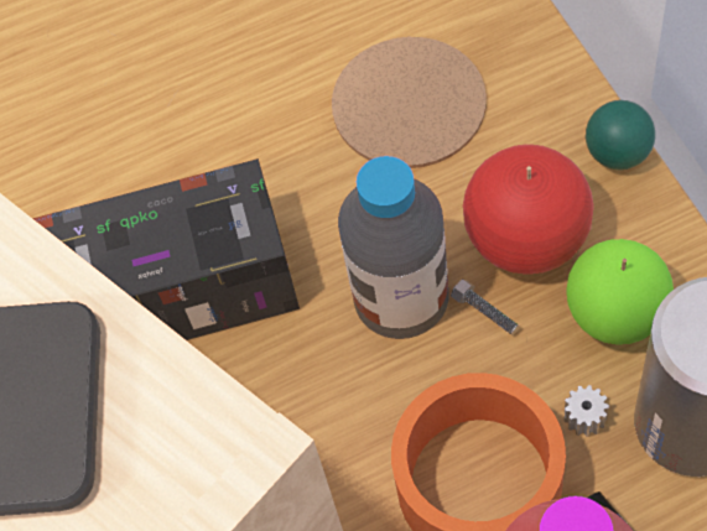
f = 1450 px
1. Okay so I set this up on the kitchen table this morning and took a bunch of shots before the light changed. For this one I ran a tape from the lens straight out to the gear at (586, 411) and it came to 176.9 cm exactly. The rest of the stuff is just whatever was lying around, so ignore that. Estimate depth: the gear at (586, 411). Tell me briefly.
Based on your figure, 176.9 cm.
